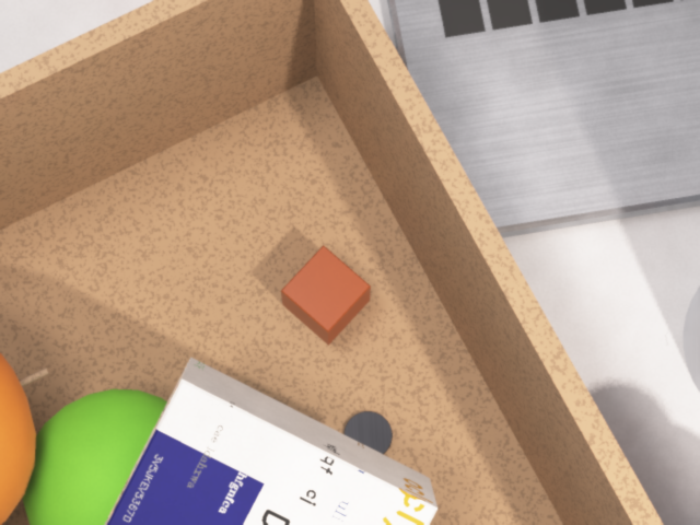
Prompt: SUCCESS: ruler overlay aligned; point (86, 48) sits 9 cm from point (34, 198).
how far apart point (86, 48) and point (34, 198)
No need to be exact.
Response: 9 cm

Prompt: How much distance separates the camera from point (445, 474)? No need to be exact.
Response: Around 55 cm

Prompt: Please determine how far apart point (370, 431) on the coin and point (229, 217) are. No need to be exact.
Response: Around 8 cm

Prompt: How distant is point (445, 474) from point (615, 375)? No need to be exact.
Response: Around 6 cm

